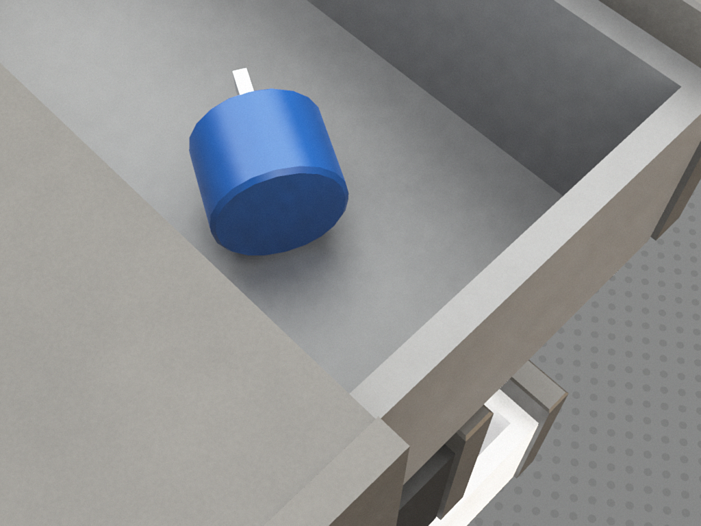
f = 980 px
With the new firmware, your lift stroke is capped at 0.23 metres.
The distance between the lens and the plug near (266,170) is 0.254 metres.
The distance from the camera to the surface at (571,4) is 0.246 metres.
